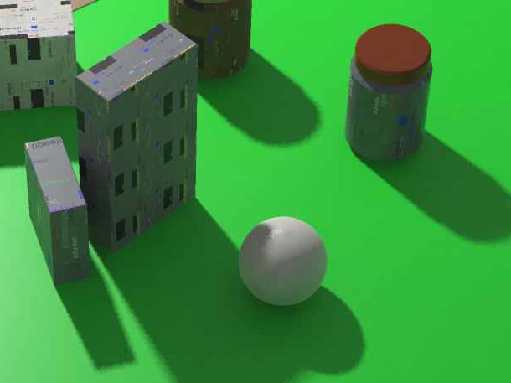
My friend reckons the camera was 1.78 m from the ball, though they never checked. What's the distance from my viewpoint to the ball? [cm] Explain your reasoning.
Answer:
True span ≈ 6.5 cm
Edge pixels: (239, 261), (327, 261)
Span in pixels = 327 - 239 = 88 px
Focal length ≈ 2040 px
Distance from the camera = focal length · true span / span in pixels = 2040 · 6.5 / 88 = 150.7 cm
